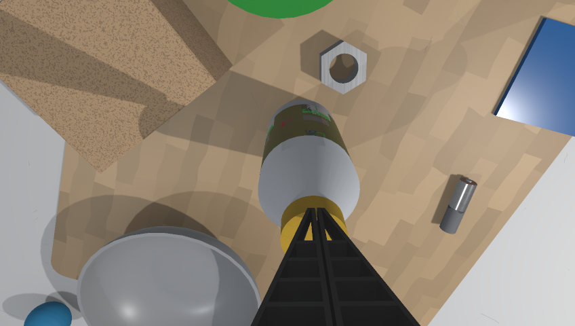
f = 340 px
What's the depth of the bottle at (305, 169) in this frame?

The bottle at (305, 169) sits about 0.169 meters away.

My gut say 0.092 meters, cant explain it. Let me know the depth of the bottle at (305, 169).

It's roughly 0.169 meters from the lens.

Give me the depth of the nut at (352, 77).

The camera is 0.25 meters from the nut at (352, 77).

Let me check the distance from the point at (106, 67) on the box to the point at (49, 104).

The distance is about 0.044 meters.

